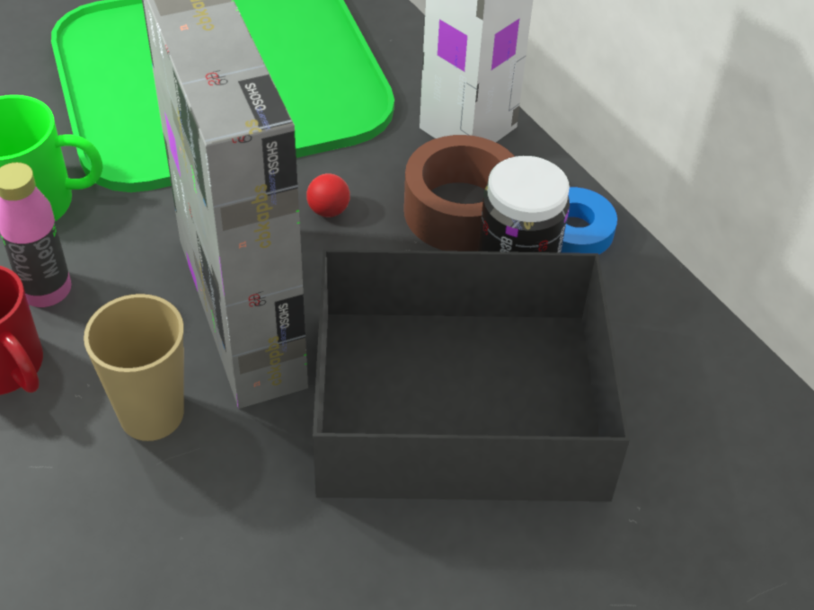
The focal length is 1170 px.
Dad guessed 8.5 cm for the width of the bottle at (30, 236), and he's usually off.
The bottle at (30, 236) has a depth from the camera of 94.3 cm.
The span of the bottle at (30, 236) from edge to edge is 4.2 cm.
